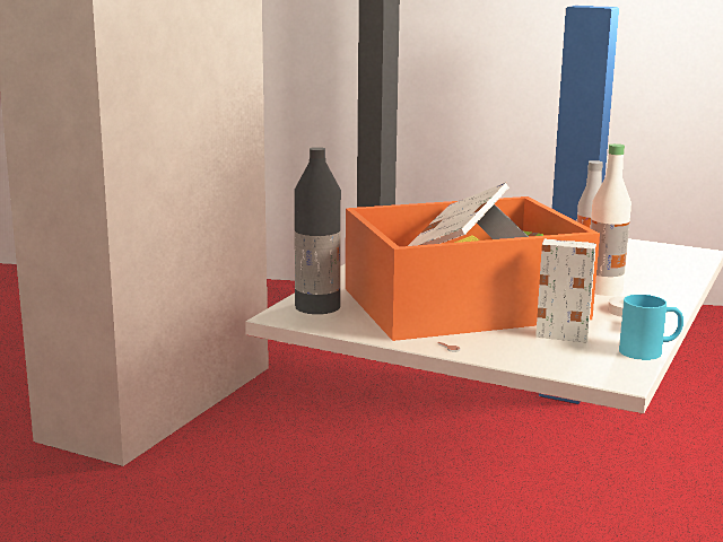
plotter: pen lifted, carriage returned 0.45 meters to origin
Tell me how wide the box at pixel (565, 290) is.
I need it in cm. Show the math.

Distance from the camera ≈ 183.1 cm
Endpoints: (539, 288), (591, 292)
Size in the image = √((591 − 539)² + (292 − 288)²) = 52 px
Focal length ≈ 1040 px
Actual size = distance from the camera × size in the image / focal length = 183.1 × 52 / 1040 = 9.2 cm
